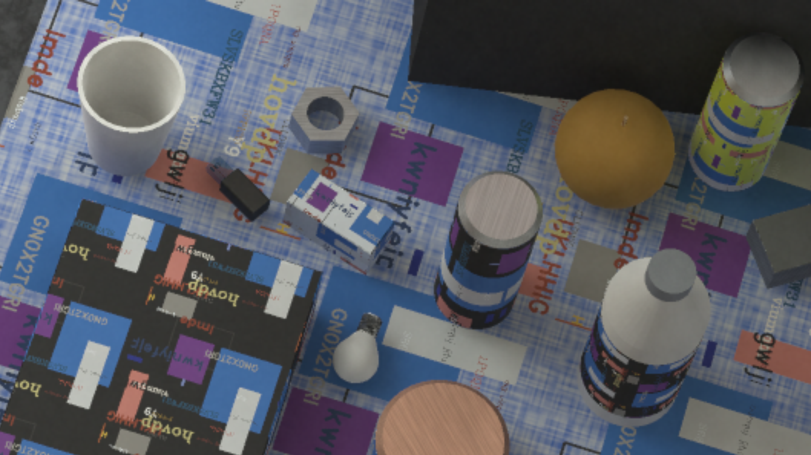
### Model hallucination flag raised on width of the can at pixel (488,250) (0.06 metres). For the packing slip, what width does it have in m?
0.05 metres

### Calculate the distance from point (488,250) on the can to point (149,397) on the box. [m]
0.23 metres

